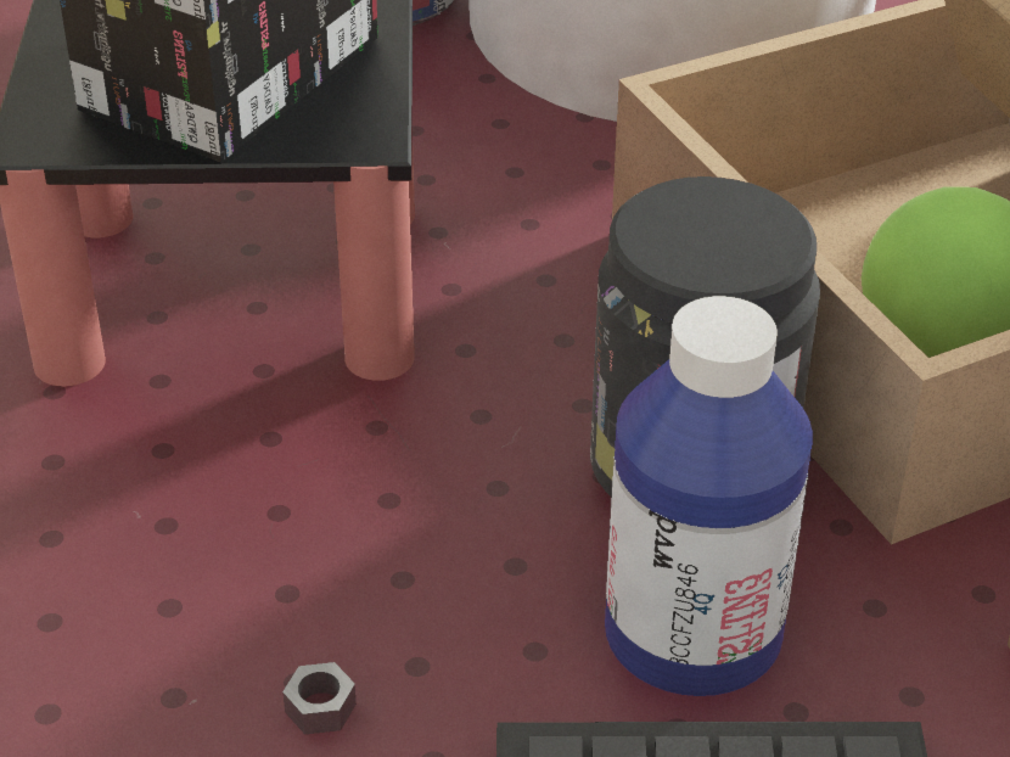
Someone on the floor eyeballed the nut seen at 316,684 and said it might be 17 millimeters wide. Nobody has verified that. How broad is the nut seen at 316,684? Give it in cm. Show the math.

Distance ≈ 58.8 cm
Opposite edges: (283, 702), (355, 694)
Size in pixels = √((355 - 283)² + (702 - 694)²) = 72 px
Focal length ≈ 1910 px
Physical size = distance × size in pixels / focal length = 58.8 × 72 / 1910 = 2.2 cm
